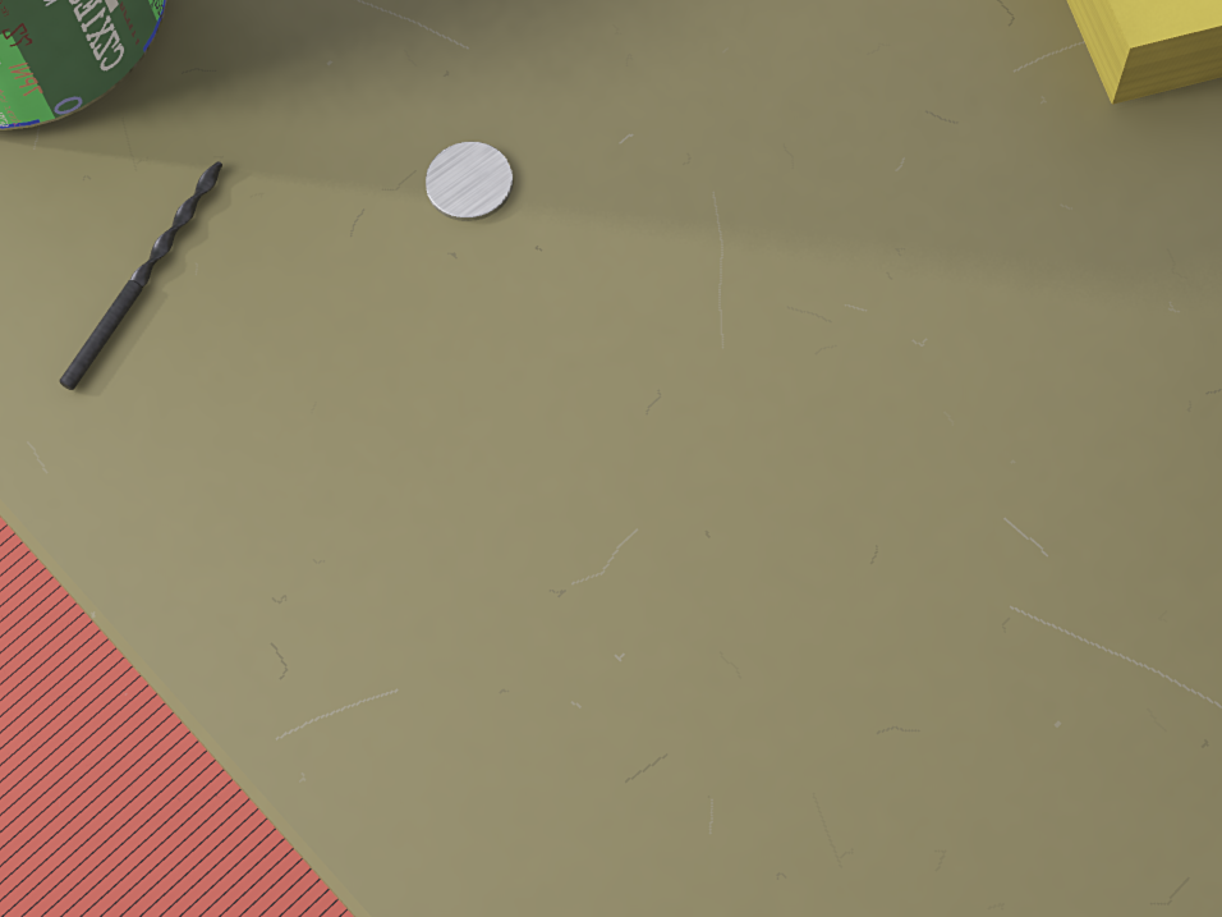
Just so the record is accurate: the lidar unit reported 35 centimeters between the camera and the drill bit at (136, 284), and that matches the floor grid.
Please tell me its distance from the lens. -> 35 centimeters.
